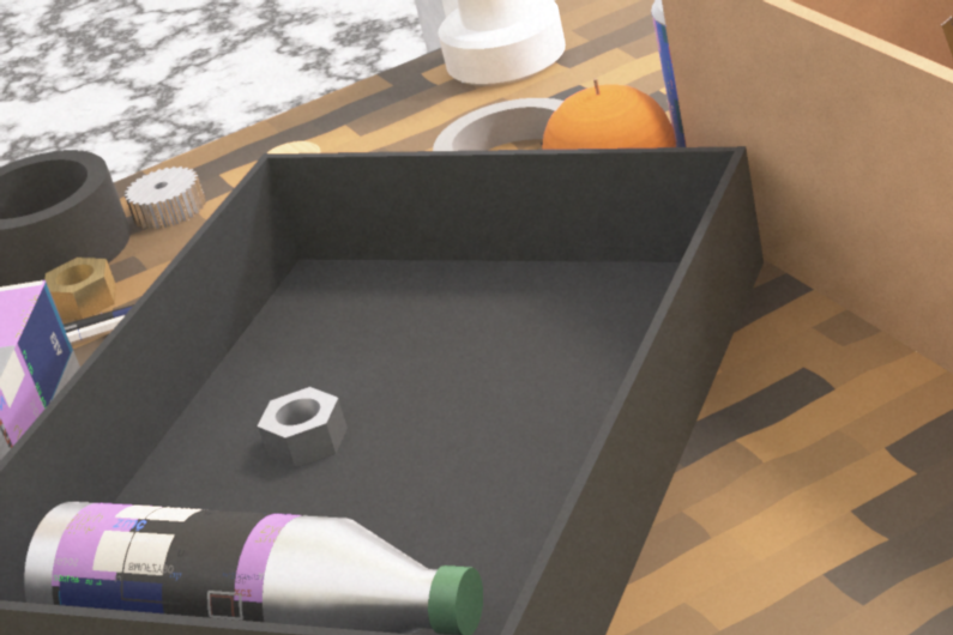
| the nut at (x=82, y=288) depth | 117 centimetres |
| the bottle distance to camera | 84 centimetres |
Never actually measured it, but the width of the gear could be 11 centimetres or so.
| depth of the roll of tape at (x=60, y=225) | 121 centimetres |
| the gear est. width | 5 centimetres |
